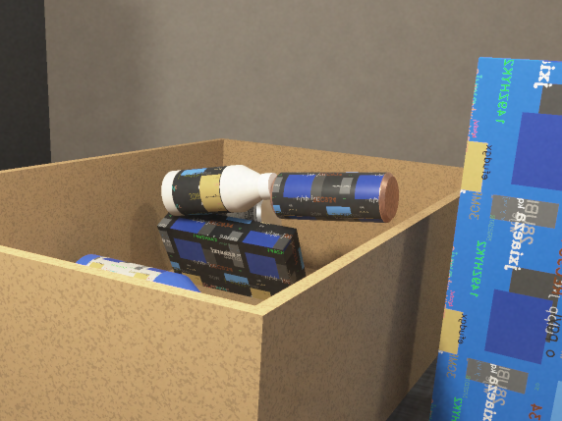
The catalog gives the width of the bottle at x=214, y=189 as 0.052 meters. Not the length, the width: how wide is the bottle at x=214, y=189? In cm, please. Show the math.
Real size = 5.2 cm (your figure)
No estimate is needed, so the answer is 5.2 cm.
